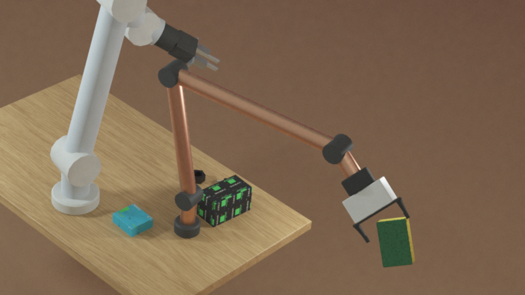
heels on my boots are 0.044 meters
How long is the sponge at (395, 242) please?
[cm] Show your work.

Distance from the camera ≈ 280.7 cm
Opposite edges: (392, 218), (399, 265)
Size in pixels = sqrt((399 - 392)^2 + (265 - 218)^2) = 48 px
Focal length ≈ 1210 px
Actual size = distance from the camera * size in pixels / focal length = 280.7 * 48 / 1210 = 11.1 cm
